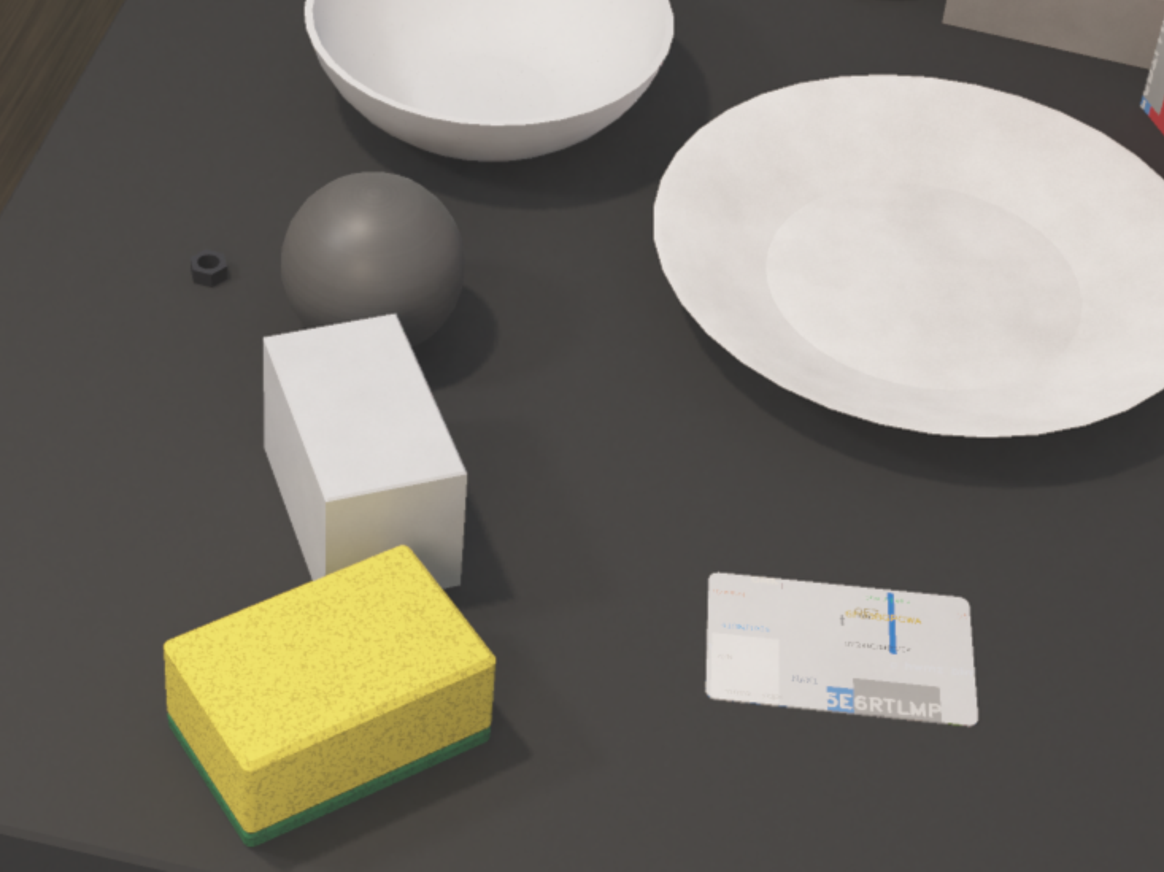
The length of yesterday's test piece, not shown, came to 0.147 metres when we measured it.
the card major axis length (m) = 0.085
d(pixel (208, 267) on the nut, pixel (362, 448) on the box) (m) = 0.17
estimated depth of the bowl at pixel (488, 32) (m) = 1.063
